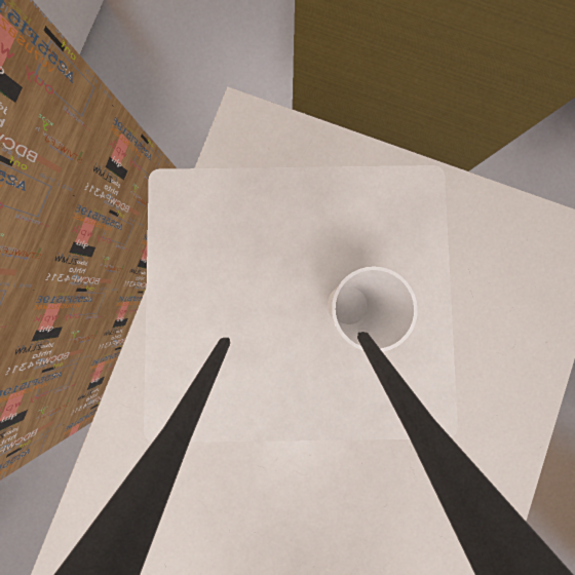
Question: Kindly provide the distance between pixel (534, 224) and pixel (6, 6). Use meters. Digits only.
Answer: 0.697

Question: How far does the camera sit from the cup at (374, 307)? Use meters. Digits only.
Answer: 0.238

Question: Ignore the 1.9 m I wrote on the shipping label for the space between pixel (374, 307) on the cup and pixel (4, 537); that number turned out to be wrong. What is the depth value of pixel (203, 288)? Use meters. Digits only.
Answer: 0.258

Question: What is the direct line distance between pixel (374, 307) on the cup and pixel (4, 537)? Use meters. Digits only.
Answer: 1.949

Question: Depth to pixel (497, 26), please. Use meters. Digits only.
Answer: 0.334

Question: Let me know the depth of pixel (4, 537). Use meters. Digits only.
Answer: 0.961

